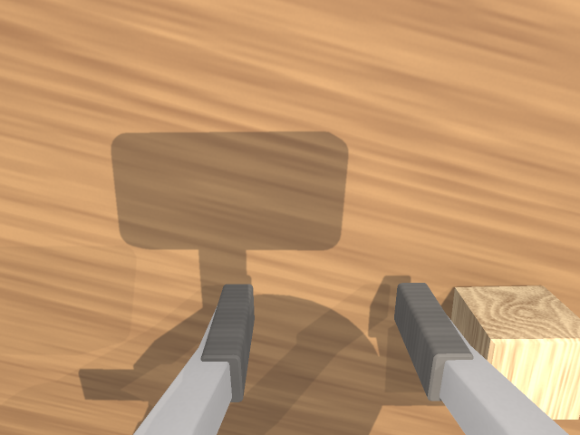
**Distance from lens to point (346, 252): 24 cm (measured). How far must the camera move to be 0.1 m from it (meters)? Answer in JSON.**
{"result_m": 0.14}

